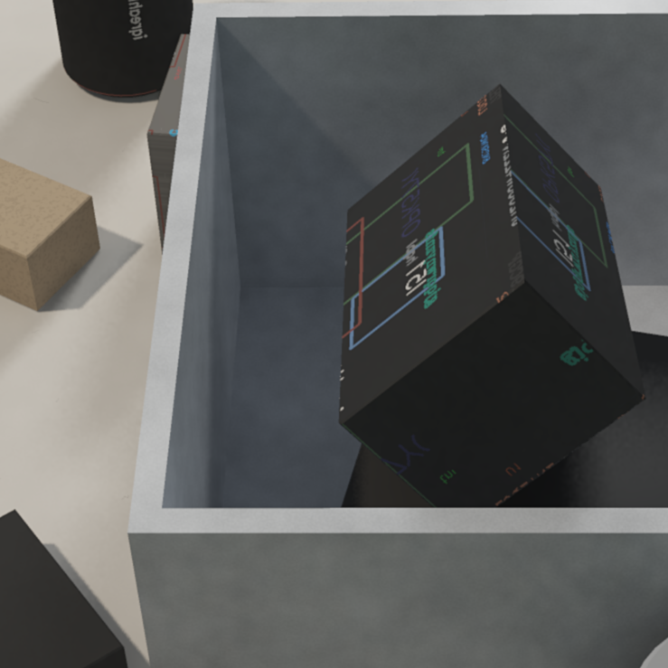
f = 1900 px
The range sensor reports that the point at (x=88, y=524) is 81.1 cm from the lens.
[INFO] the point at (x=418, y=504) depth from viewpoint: 72 cm.
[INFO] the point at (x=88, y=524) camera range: 81.1 cm.
